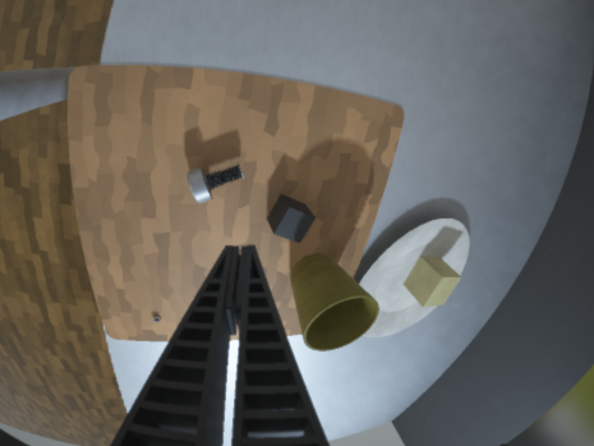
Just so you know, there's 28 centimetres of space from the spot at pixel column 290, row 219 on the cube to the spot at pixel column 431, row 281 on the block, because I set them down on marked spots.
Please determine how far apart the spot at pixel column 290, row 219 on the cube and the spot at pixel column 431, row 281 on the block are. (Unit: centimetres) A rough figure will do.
28 centimetres
